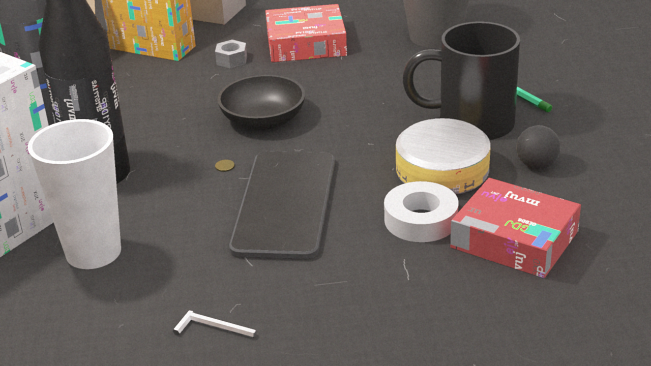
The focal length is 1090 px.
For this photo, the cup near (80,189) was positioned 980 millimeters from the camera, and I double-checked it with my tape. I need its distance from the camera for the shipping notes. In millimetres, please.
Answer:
It's 980 millimeters.
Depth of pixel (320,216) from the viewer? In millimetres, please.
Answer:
It's 1079 millimeters away.
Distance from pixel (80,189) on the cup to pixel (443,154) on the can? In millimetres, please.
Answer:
366 millimeters
